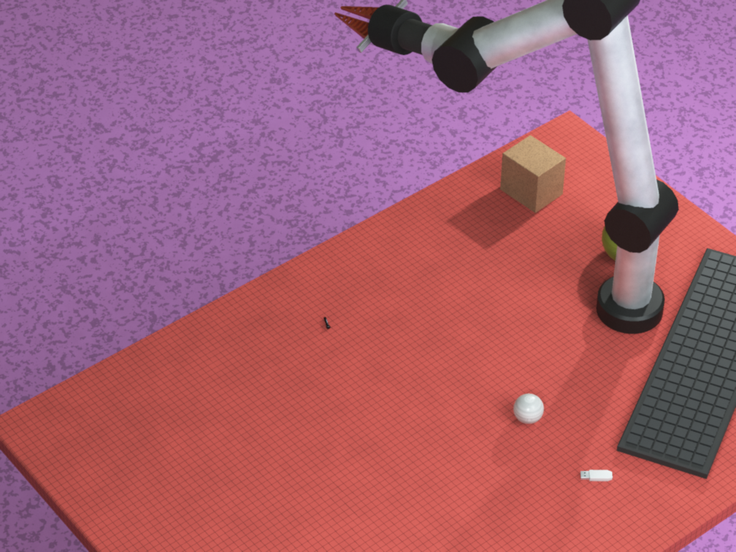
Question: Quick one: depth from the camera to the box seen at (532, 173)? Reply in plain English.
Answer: Maybe 3.2 m.

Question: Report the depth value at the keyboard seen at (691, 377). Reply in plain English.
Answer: I'd say 2.98 m.

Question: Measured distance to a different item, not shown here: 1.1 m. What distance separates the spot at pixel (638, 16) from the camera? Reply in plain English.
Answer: The depth is 4.63 m.

